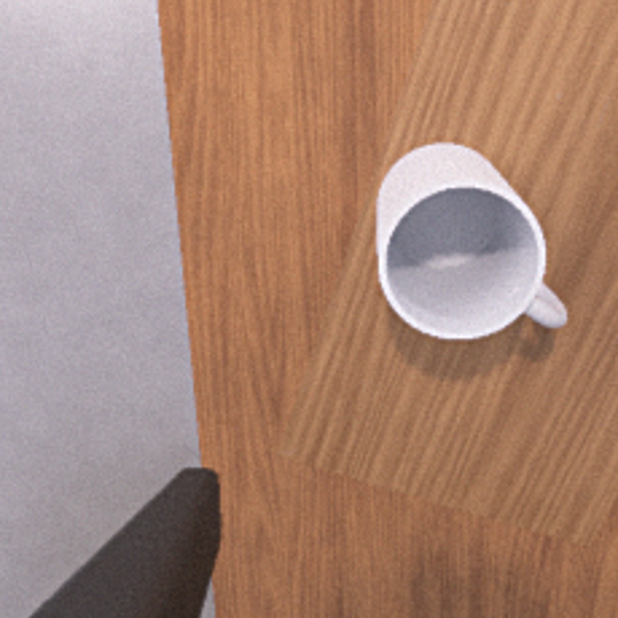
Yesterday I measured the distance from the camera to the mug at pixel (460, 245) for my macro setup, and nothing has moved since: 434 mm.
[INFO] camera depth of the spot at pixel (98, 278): 1180 mm.
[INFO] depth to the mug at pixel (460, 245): 434 mm.
